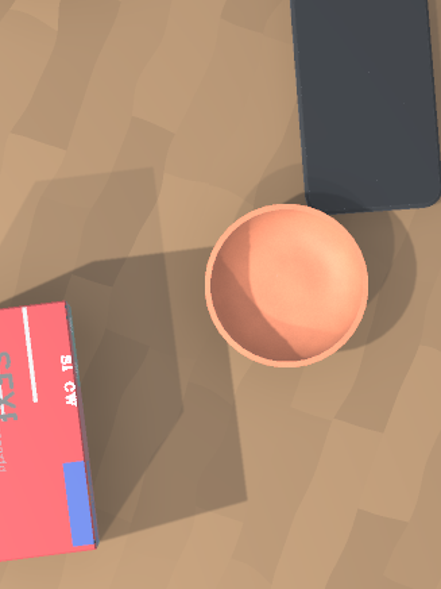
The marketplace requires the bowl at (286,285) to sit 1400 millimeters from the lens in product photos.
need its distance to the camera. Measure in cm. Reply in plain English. It's 122.9 cm away.
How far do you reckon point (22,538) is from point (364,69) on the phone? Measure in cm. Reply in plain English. I'd say 30.7 cm.
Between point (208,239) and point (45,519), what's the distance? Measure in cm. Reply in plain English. 18.1 cm or so.
